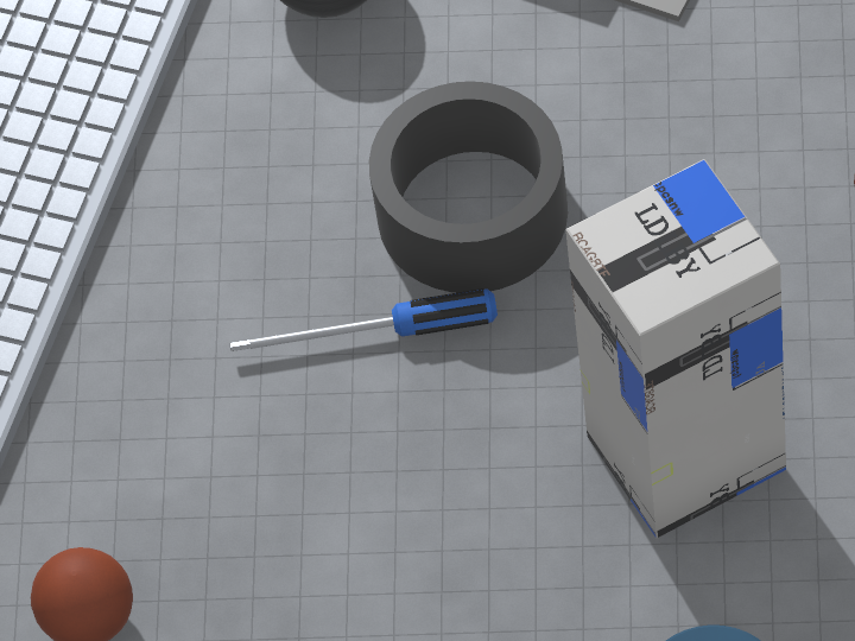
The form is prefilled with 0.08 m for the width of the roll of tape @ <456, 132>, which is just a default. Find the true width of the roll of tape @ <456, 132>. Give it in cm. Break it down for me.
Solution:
Distance from the camera ≈ 225.7 cm
Endpoints: (373, 196), (564, 177)
Size in pixels = sqrt((564 - 373)^2 + (196 - 177)^2) = 192 px
Focal length ≈ 4480 px
Real size = distance from the camera * size in pixels / focal length = 225.7 * 192 / 4480 = 9.7 cm
